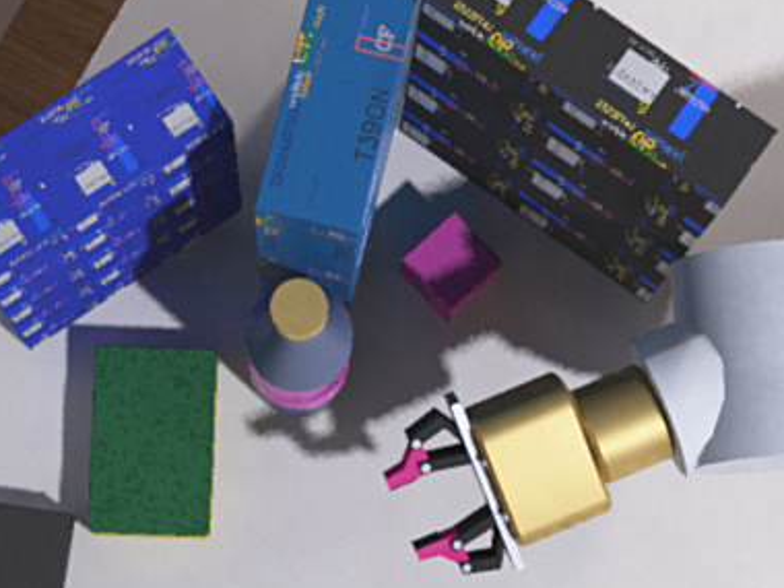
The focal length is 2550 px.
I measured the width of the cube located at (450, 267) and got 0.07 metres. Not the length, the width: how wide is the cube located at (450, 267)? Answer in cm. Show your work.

True span = 7.0 cm (given)
No estimate is needed, so the answer is 7.0 cm.
